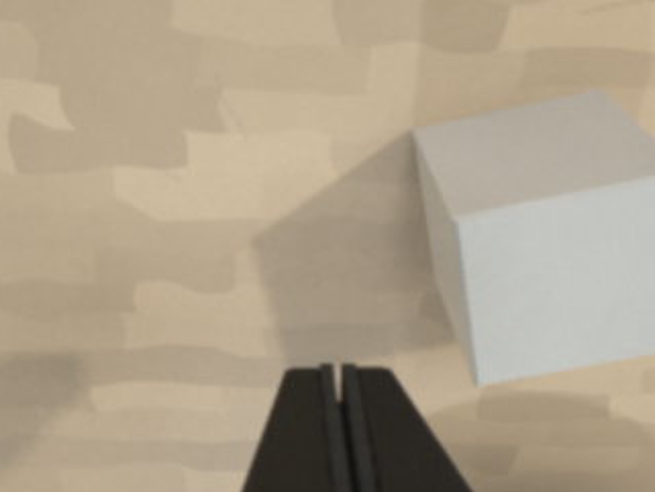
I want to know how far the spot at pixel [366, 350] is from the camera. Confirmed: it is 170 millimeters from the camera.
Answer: 170 millimeters
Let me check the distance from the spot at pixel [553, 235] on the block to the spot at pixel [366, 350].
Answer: 62 millimeters
